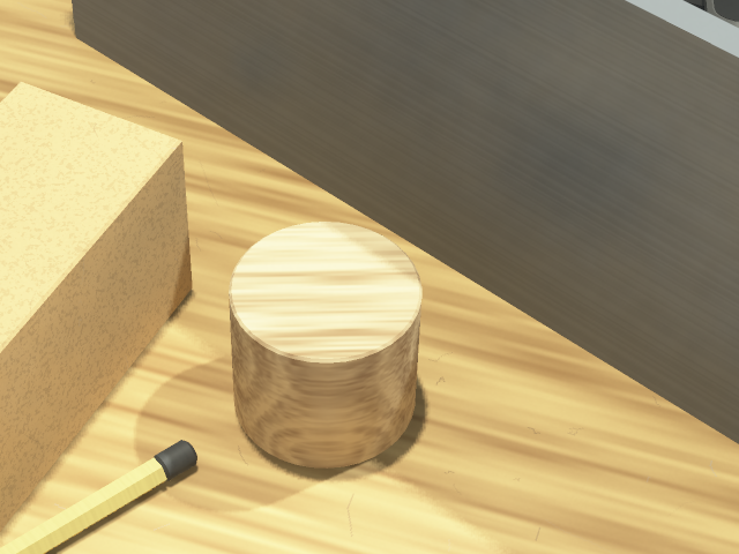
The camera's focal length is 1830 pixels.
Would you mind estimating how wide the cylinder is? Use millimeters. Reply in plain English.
Width-wise, the cylinder comes in at 48 millimetres.
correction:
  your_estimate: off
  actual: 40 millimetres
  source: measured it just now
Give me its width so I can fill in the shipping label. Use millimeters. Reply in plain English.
For the cylinder, the width is 40 millimetres.
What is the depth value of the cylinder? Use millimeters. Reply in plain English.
The cylinder is at a depth of 380 millimetres.
